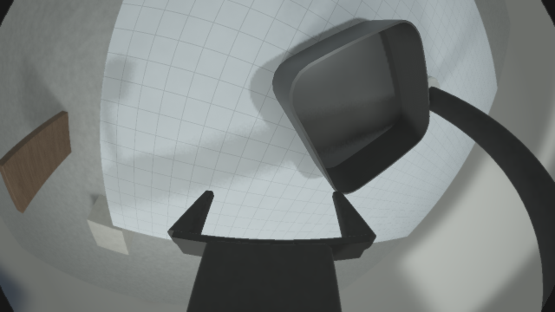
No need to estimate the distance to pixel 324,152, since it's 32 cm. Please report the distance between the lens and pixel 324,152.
32 cm, as you mentioned.

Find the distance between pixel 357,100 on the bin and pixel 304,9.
I get 16.2 cm.

